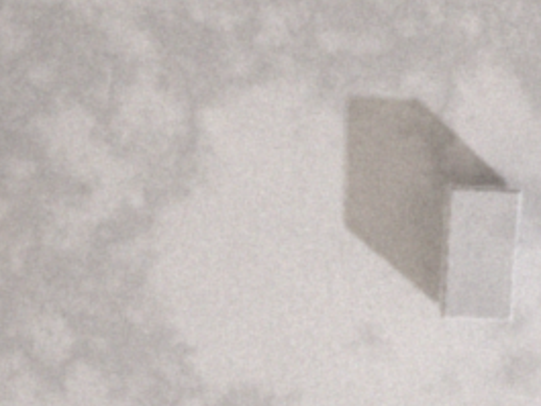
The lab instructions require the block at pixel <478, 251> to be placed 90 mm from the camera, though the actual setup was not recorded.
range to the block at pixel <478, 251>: 289 mm
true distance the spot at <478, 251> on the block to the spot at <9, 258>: 216 mm
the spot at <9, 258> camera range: 355 mm
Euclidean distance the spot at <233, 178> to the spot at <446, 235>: 100 mm
